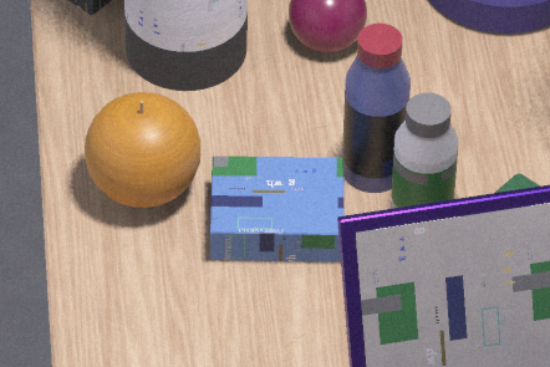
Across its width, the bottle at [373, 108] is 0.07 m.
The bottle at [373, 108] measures 0.07 m across.
